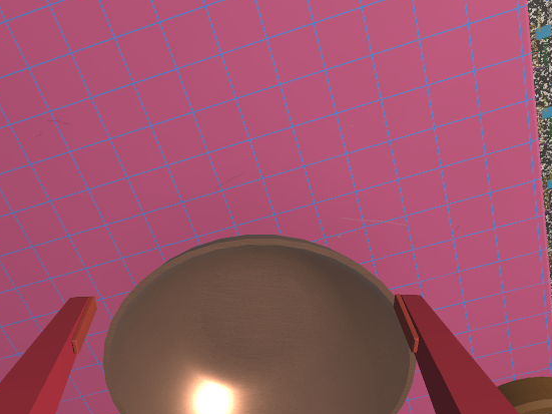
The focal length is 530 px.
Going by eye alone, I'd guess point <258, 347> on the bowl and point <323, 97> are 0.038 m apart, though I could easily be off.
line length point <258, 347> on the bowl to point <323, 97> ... 0.145 m
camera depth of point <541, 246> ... 0.289 m
